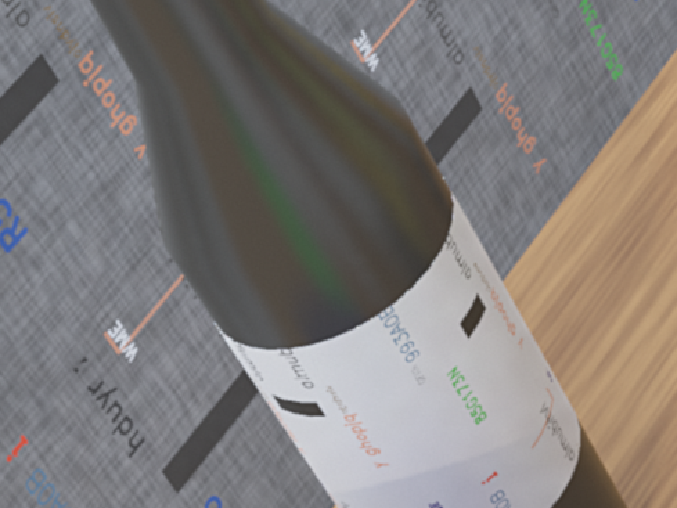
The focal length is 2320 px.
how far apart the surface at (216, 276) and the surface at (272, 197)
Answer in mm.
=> 24 millimeters.
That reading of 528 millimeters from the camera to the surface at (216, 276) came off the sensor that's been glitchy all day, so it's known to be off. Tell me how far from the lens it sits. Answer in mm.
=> 486 millimeters.
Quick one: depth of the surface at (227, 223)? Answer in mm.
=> 478 millimeters.
